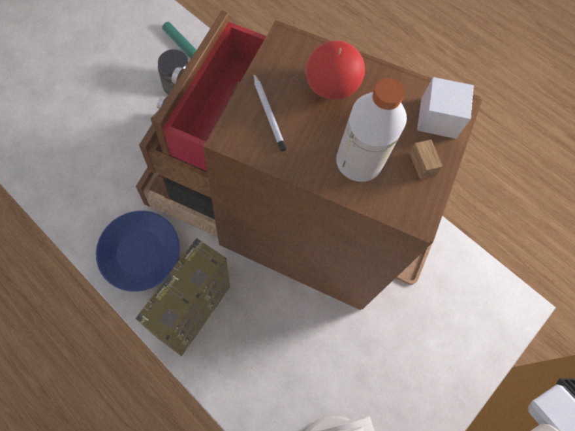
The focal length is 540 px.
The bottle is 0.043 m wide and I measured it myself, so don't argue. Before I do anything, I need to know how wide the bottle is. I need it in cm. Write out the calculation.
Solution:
True size ~ 4.3 cm (from the question)
No estimate is needed, so the answer is 4.3 cm.
